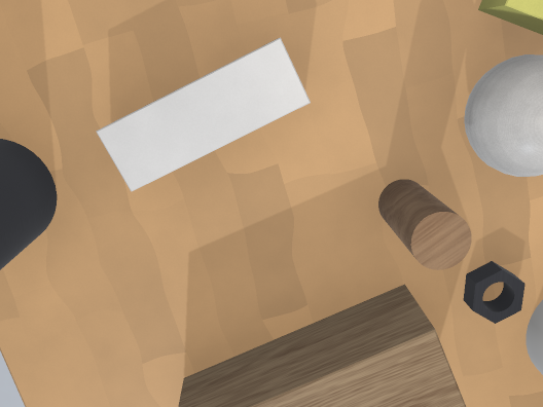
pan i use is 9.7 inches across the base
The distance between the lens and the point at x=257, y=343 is 15.4 inches.
